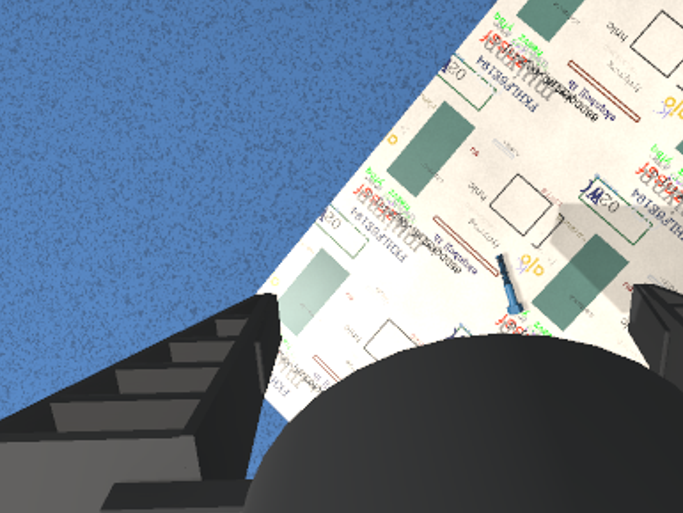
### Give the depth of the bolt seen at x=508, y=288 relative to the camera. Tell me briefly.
Roughly 22.9 cm.

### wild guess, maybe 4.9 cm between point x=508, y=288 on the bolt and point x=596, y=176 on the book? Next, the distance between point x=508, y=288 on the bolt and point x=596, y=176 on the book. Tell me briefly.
Looks like 4.6 cm.

